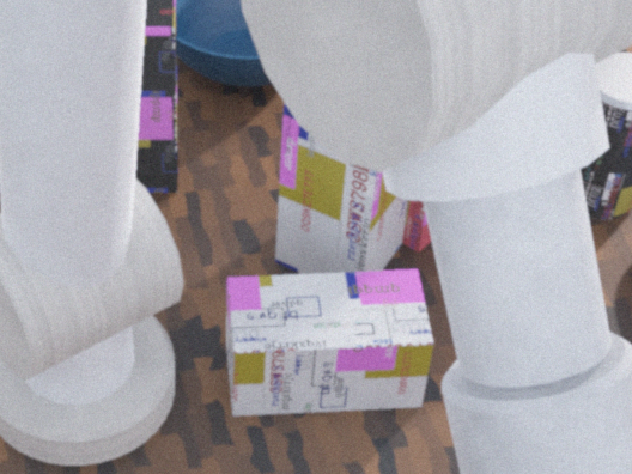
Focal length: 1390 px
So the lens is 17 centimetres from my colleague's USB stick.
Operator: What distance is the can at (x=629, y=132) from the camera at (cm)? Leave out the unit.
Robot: 105.4
